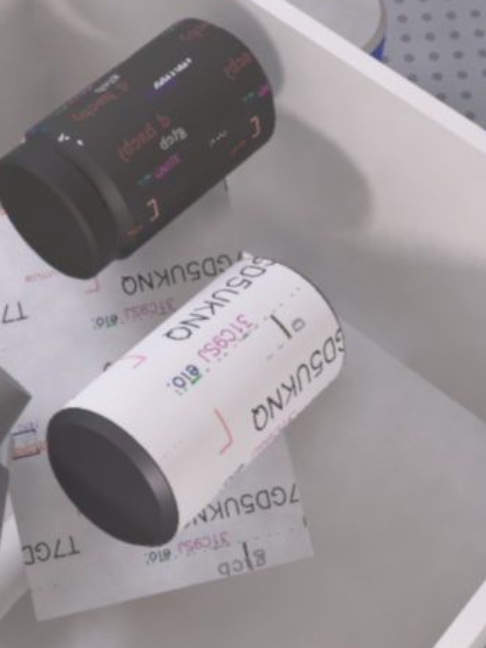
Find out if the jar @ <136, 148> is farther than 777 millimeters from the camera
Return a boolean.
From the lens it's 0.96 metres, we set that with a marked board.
true
